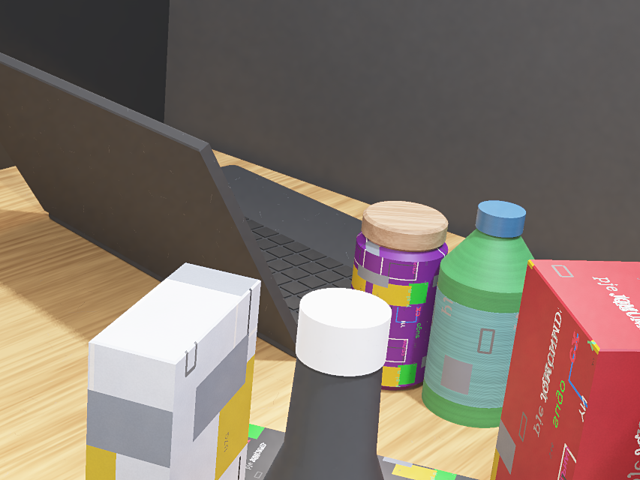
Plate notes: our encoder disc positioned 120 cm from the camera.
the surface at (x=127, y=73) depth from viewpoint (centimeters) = 123.9
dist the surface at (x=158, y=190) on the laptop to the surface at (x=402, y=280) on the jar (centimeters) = 17.2
